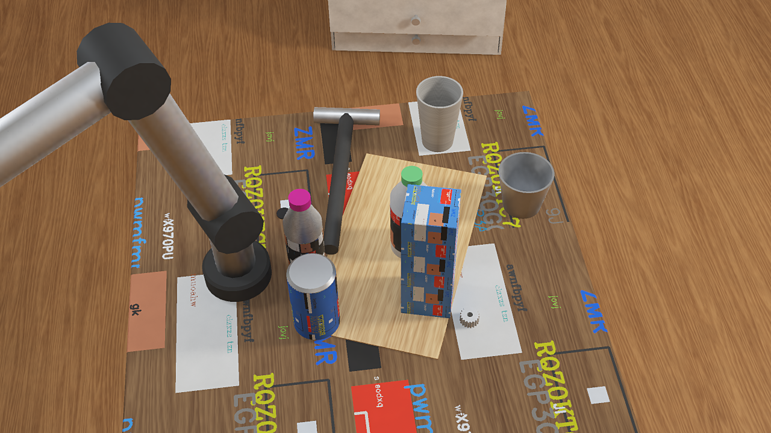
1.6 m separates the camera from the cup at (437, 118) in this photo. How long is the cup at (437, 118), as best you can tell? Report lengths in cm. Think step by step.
Distance = 160.0 cm (from the question)
Edges: (439, 76), (439, 151)
Apparent span = 151 - 76 = 75 px
Focal length ≈ 960 px
True span = distance × apparent span / focal length = 160.0 × 75 / 960 = 12.5 cm
